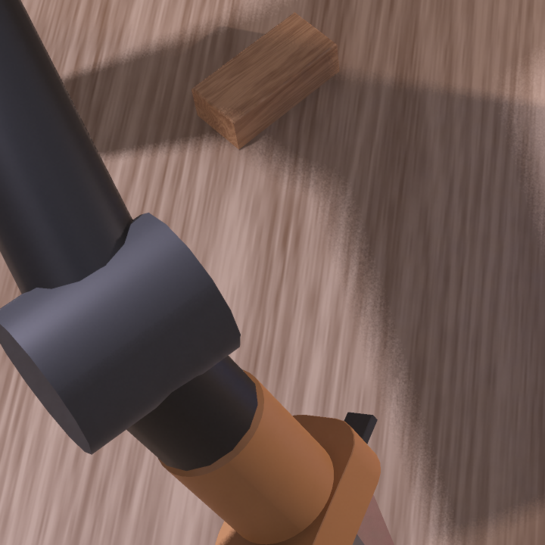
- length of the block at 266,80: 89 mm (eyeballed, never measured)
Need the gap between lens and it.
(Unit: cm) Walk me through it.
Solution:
True size ≈ 11.1 cm
Endpoints: (209, 123), (323, 35)
Size in the image = √((323 − 209)² + (123 − 35)²) = 144 px
Focal length ≈ 1550 px
Distance from the camera = focal length × true size / size in the image = 1550 × 11.1 / 144 = 119.5 cm
